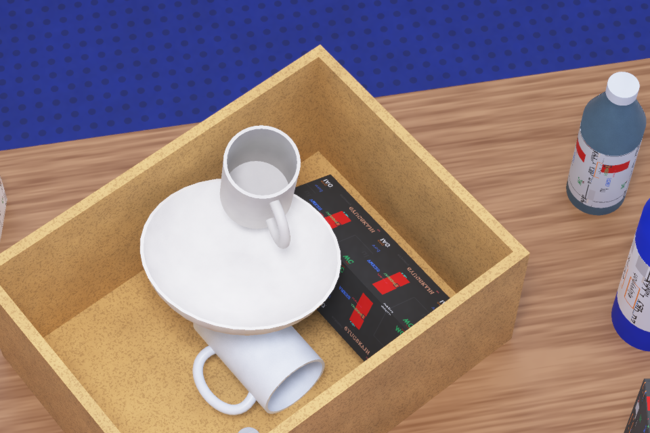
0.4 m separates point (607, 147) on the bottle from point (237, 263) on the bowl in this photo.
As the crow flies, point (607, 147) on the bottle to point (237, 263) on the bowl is 0.4 m.
